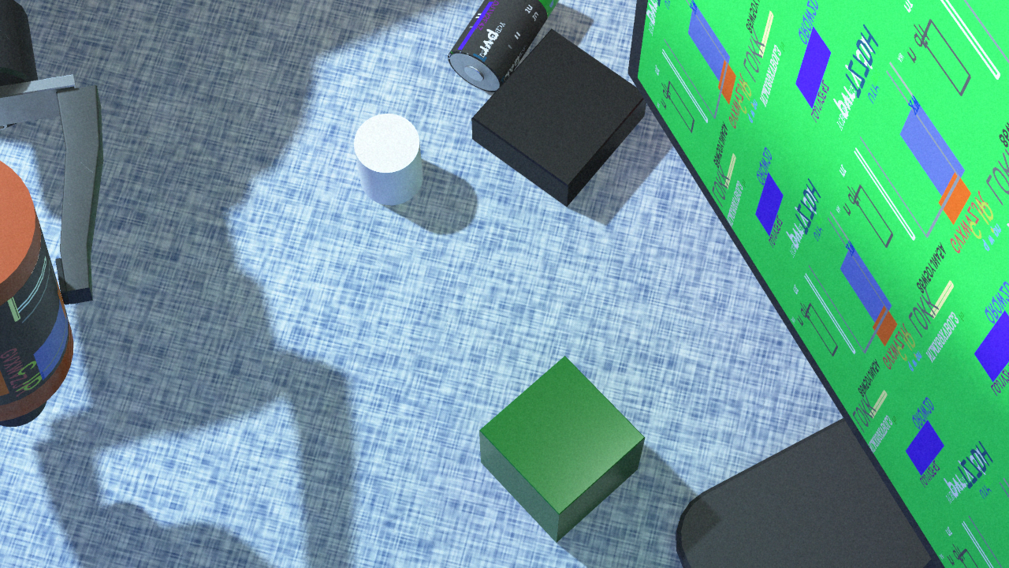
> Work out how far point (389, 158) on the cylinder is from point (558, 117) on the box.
Estimated: 9 cm.
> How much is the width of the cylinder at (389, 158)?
Around 3.1 cm across.
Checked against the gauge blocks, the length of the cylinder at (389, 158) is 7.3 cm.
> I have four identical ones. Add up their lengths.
That comes to 29.2 cm.
